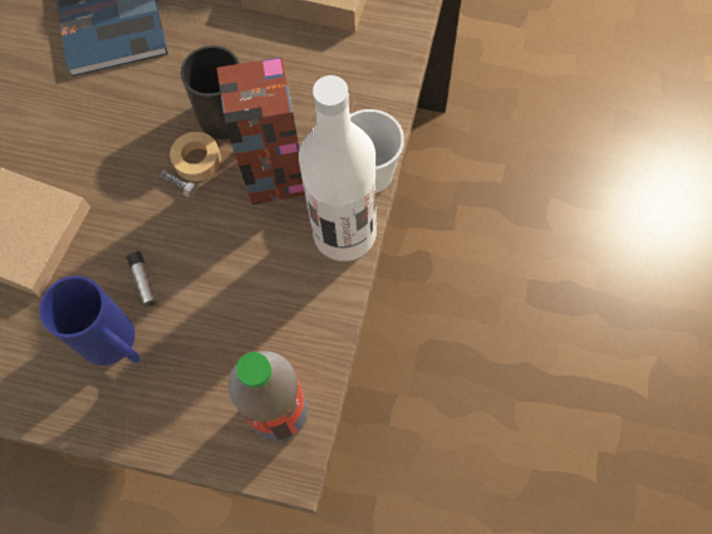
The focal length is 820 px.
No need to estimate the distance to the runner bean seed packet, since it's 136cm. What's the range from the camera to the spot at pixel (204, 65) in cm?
100
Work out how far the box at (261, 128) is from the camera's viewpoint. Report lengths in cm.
85
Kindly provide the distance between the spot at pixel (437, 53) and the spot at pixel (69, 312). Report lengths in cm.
94
